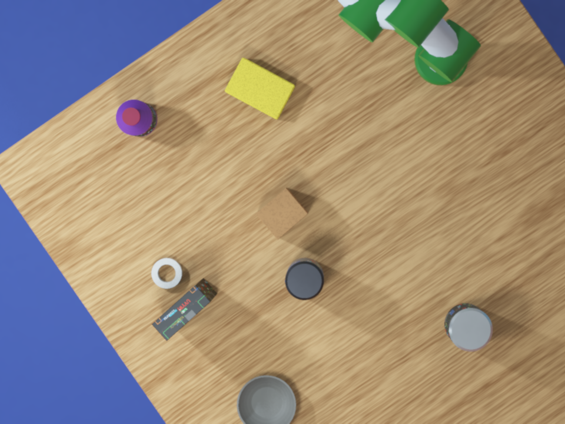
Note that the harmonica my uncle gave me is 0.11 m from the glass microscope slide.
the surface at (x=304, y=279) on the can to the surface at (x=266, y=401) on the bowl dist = 0.26 m
